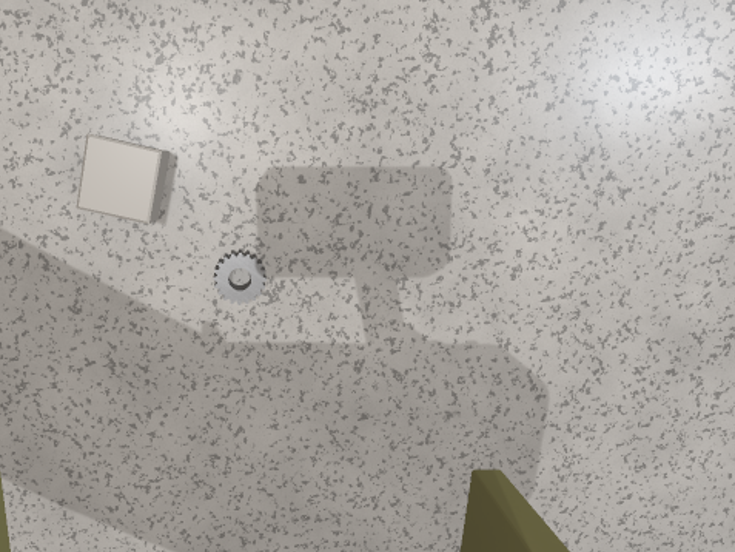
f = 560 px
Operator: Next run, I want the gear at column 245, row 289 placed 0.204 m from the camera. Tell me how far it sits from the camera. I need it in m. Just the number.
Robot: 0.269
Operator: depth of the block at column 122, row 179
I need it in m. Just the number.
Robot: 0.228
